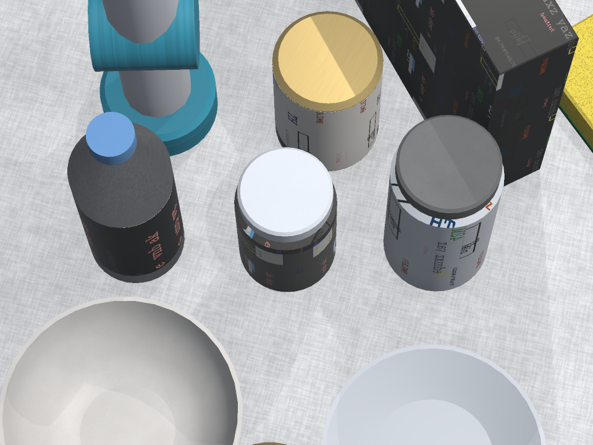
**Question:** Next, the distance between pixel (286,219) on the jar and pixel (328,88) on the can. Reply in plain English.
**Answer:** Roughly 0.097 metres.

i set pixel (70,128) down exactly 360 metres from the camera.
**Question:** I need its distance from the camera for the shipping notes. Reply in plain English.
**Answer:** About 1.308 metres, going by the photo. Is 360 metres a typo?

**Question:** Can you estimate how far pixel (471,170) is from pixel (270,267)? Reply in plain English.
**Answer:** Estimated: 0.163 metres.

